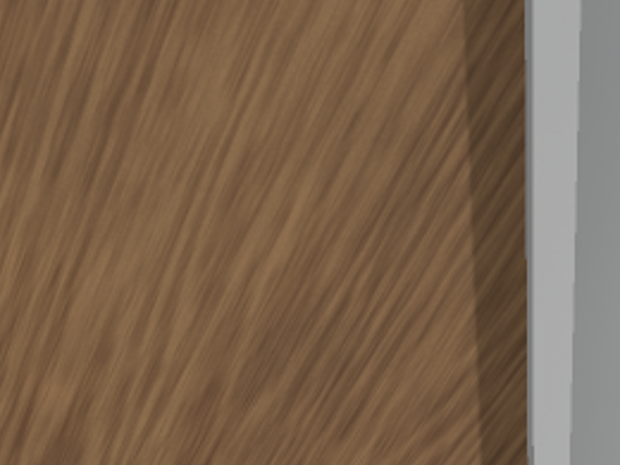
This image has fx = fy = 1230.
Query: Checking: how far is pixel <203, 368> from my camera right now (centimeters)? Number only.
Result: 24.2
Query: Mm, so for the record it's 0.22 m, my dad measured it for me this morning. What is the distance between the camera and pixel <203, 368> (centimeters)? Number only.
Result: 22
